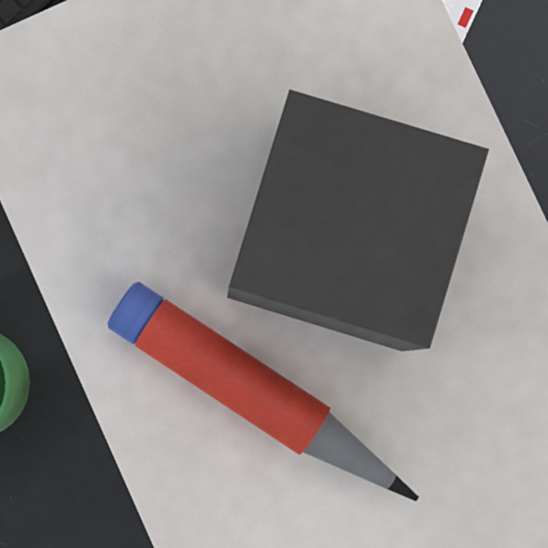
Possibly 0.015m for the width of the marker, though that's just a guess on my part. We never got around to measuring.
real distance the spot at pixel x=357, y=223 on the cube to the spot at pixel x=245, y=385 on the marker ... 0.069m
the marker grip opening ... 0.018m
